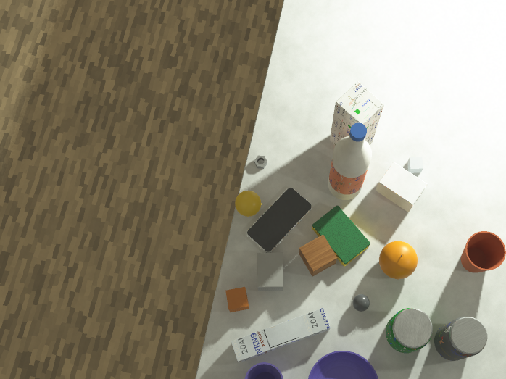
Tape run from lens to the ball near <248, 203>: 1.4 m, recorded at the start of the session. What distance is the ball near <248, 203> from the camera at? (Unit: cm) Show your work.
Distance ≈ 140.0 cm, as given
So the depth is 140.0 cm.
